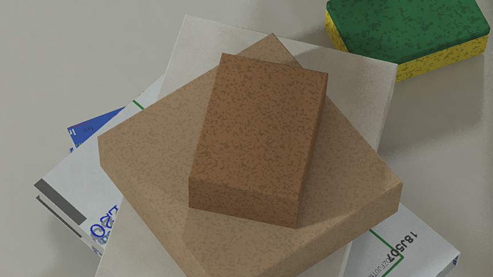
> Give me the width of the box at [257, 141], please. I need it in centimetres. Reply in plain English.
The box at [257, 141] has a width of 5.8 centimeters.
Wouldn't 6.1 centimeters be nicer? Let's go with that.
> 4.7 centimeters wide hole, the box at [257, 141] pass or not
Nope.
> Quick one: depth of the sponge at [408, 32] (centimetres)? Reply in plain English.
The camera depth at the sponge at [408, 32] is 109.6 centimeters.
